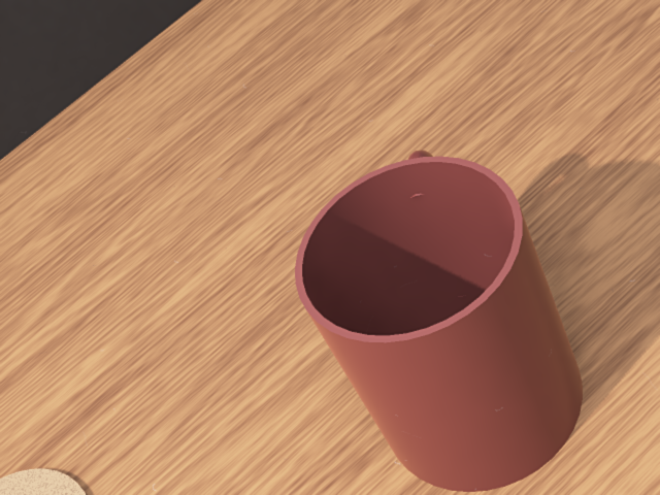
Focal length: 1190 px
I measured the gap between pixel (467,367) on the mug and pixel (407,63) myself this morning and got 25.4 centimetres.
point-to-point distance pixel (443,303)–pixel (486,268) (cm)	2.7
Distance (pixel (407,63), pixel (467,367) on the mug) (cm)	25.4
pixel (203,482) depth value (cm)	47.1
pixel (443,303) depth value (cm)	46.2
